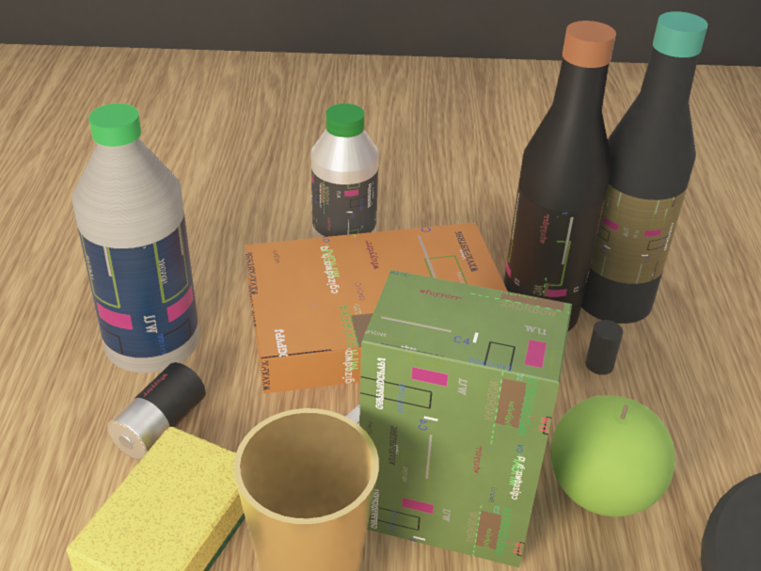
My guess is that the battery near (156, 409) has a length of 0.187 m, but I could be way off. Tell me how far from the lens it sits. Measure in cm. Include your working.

Physical size ≈ 6.8 cm
Edges: (118, 447), (195, 373)
Size in the image = √((195 − 118)² + (447 − 373)²) = 107 px
Focal length ≈ 930 px
Depth = focal length × physical size / size in the image = 930 × 6.8 / 107 = 59.1 cm
